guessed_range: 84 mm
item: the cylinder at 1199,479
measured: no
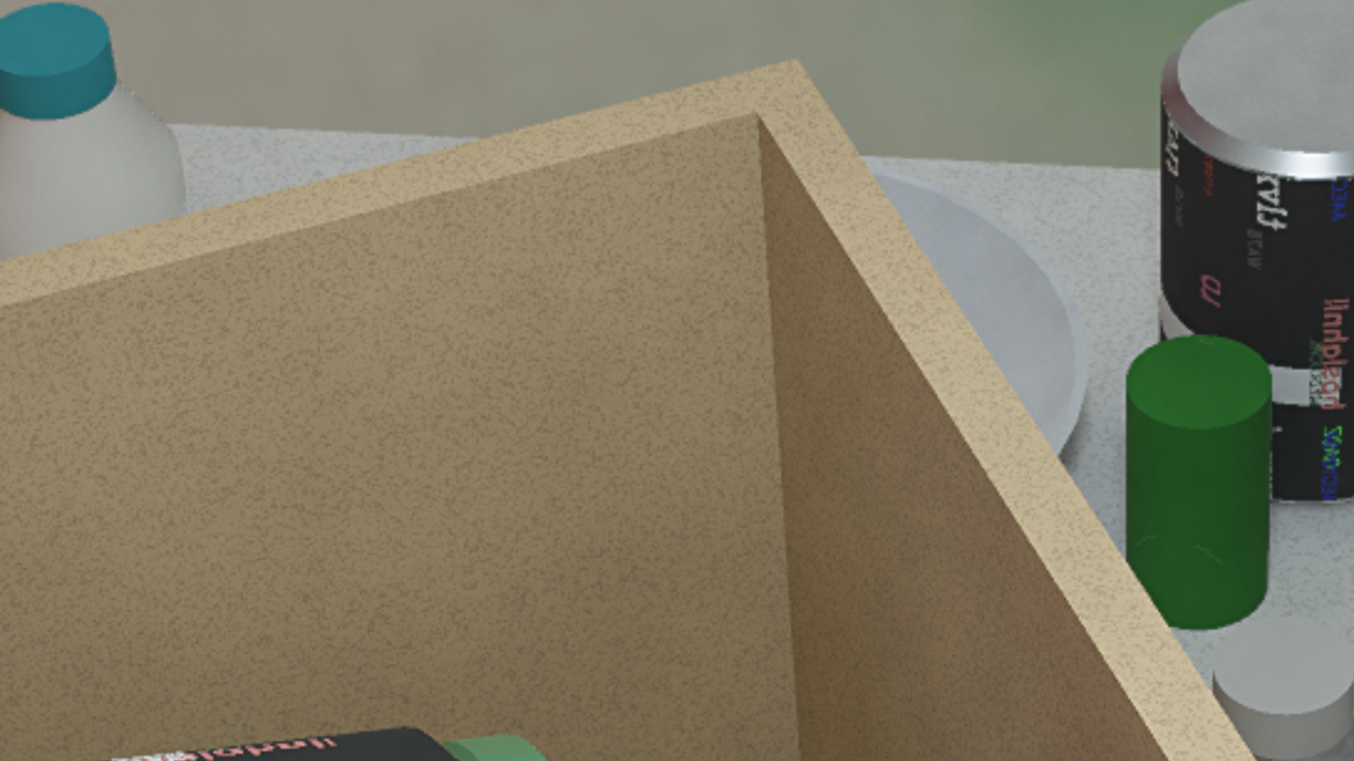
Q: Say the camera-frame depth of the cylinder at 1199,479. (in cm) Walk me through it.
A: Physical span ≈ 7.2 cm
Edges: (1199, 335), (1199, 628)
Span in the image = 628 - 335 = 293 px
Focal length ≈ 4900 px
Distance = focal length × physical span / span in the image = 4900 × 7.2 / 293 = 120.4 cm
